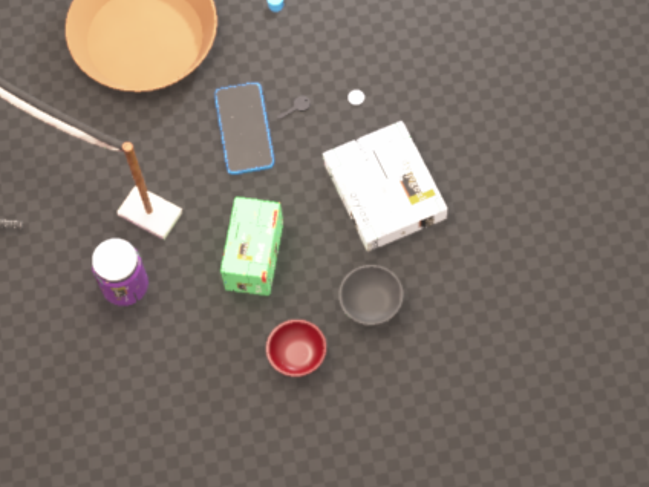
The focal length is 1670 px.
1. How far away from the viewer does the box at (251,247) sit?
It's 2.47 meters away.
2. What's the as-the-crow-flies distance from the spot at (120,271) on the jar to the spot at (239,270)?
Roughly 0.17 meters.
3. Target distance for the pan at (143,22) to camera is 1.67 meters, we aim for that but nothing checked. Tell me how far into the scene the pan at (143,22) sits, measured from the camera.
Roughly 2.71 meters from the viewpoint.
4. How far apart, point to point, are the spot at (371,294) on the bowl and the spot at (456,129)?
I'd say 0.31 meters.
